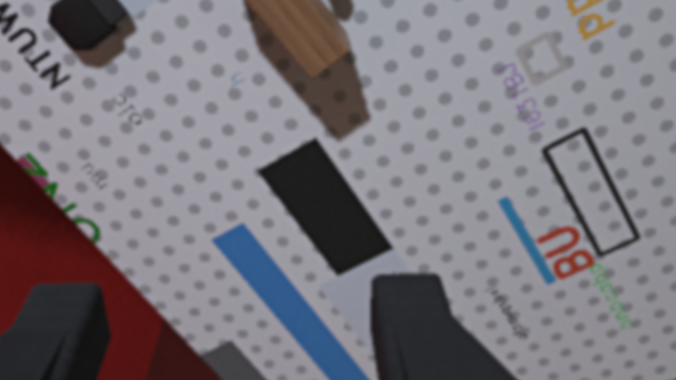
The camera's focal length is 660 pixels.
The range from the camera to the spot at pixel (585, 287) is 38.4 cm.
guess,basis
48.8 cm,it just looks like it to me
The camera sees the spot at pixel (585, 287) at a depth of 38.4 cm.
